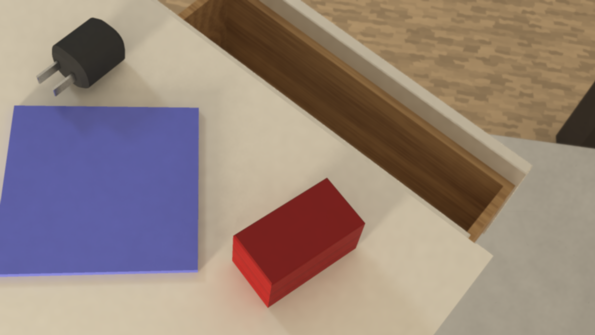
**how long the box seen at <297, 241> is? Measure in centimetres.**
6.7 cm.

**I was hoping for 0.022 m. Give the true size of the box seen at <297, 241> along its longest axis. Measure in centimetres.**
6.7 cm.

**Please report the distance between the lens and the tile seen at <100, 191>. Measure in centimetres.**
42.1 cm.

